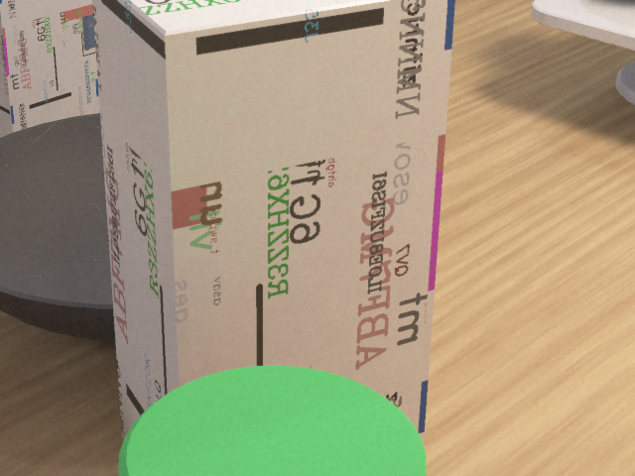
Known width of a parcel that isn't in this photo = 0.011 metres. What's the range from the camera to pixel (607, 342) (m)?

0.542 metres

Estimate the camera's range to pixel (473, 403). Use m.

0.504 metres

